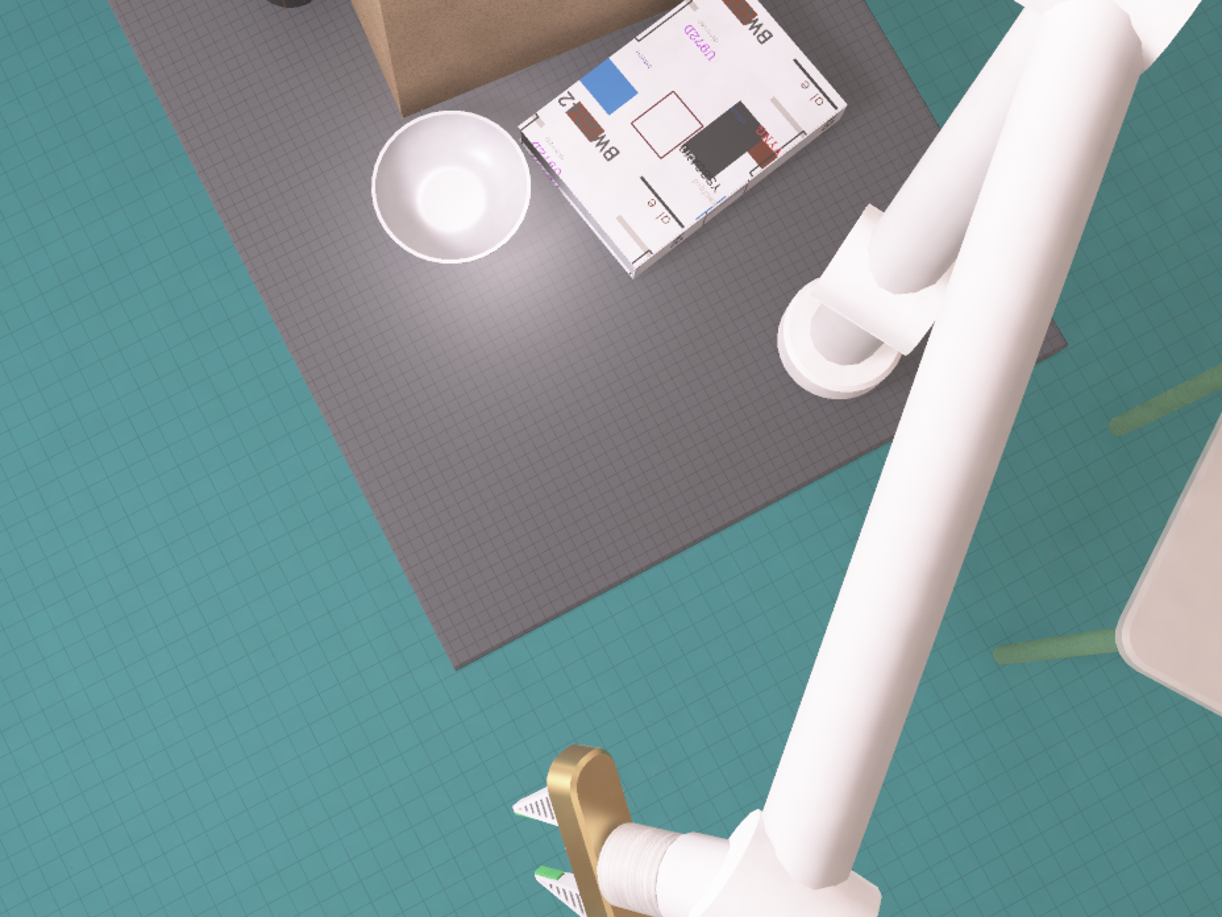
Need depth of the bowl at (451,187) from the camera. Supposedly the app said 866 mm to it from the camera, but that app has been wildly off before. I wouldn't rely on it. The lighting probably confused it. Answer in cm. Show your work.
True size ≈ 12.8 cm
Edges: (371, 187), (530, 187)
Size in the image = 530 - 371 = 159 px
Focal length ≈ 1440 px
Distance from the camera = focal length * true size / size in the image = 1440 * 12.8 / 159 = 115.9 cm
